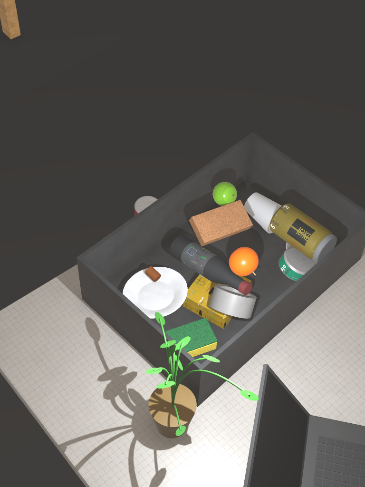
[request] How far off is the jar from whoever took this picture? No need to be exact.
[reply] 6 feet or so.
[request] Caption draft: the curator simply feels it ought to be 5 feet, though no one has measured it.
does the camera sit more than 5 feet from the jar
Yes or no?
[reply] Yes.
